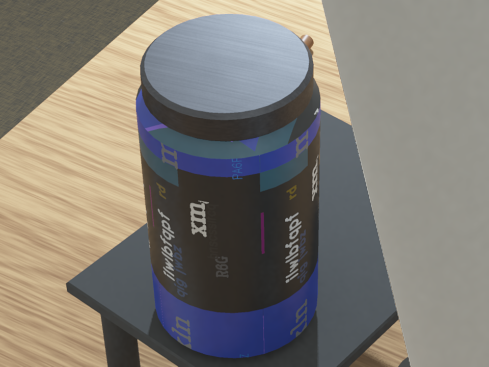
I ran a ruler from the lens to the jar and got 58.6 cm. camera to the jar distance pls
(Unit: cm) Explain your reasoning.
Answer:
Distance = 58.6 cm (from the question)
Answer: 58.6 cm
